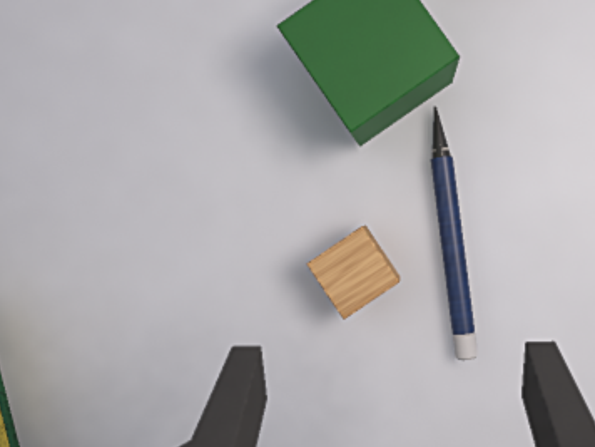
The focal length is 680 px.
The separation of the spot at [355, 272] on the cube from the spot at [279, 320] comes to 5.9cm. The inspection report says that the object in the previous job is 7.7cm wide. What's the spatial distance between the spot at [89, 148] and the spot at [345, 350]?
Straight line: 17.2cm.
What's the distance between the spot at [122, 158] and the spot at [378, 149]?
I get 13.5cm.
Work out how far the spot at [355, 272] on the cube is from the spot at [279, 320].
No need to estimate: it's 5.9cm.
